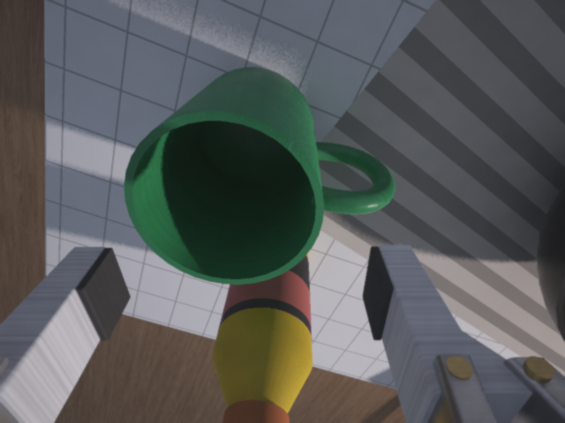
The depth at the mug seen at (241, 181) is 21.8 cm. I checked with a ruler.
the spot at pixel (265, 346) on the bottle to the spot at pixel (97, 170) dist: 16.4 cm
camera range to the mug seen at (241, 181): 21.8 cm
